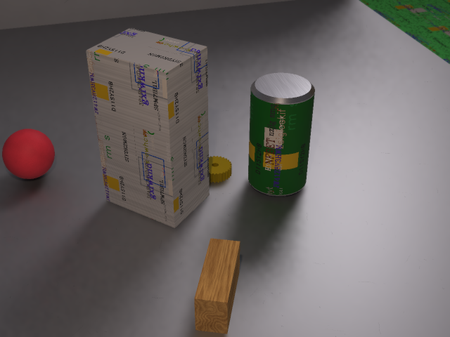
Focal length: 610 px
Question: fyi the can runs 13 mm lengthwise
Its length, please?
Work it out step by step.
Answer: 13 mm can't be right, so I'll go by the picture.
Distance from the camera ≈ 65.2 cm
Opposite edges: (279, 196), (283, 73)
Size in pixels = √((283 − 279)² + (196 − 73)²) = 123 px
Real size = distance from the camera × size in pixels / focal length = 65.2 × 123 / 610 = 13.1 cm
